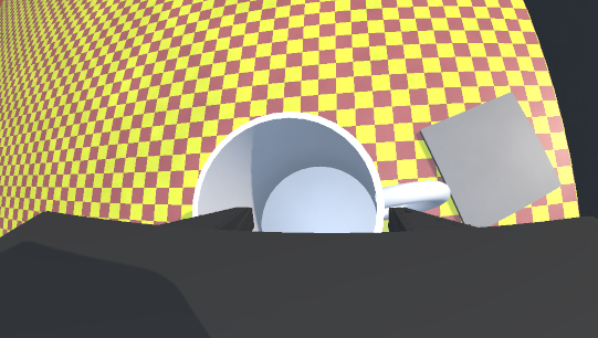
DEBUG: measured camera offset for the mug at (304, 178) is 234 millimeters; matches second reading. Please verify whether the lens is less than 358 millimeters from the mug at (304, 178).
Yes.
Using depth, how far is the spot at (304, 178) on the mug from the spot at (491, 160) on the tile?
About 133 millimeters.
